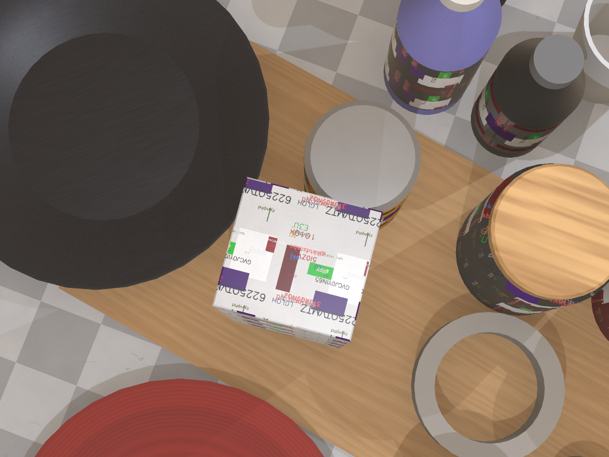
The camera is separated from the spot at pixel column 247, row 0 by 81.9 cm.
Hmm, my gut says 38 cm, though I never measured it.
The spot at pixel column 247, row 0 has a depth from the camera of 81.9 cm.
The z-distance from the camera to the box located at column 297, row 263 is 59.3 cm.
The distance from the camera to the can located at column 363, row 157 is 68.9 cm.
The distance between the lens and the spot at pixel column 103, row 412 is 76.5 cm.
